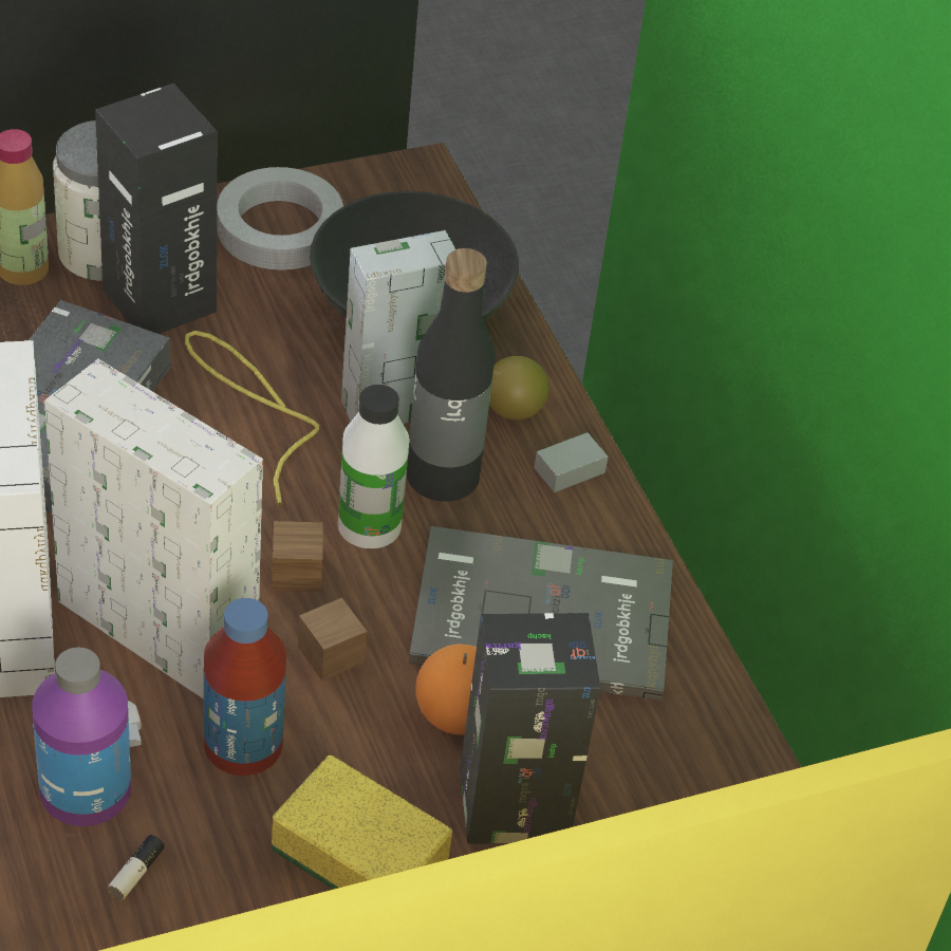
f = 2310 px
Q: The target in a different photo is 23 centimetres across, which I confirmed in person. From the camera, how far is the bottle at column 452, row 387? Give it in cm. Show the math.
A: Physical span ≈ 5.9 cm
Edge pixels: (415, 370), (491, 379)
Span in the image = √((491 − 415)² + (379 − 370)²) = 77 px
Distance from the camera = focal length × physical span / span in the image = 2310 × 5.9 / 77 = 177.0 cm
